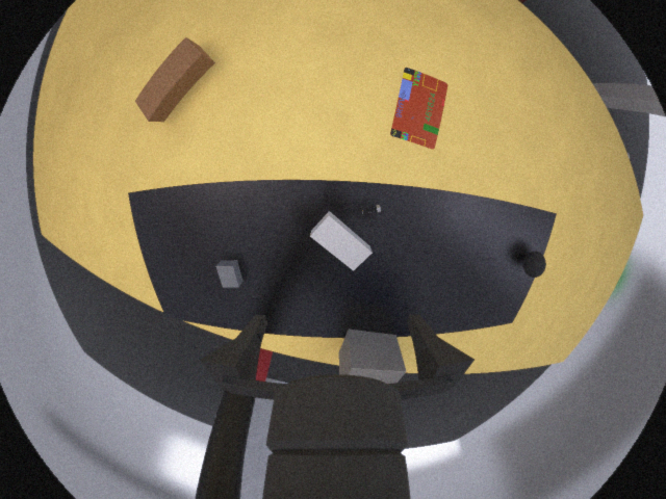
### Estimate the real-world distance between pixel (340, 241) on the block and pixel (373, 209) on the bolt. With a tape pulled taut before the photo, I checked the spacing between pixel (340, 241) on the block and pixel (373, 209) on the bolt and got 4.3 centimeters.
4.3 centimeters

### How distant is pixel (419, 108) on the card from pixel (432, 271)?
approximately 17.6 centimeters

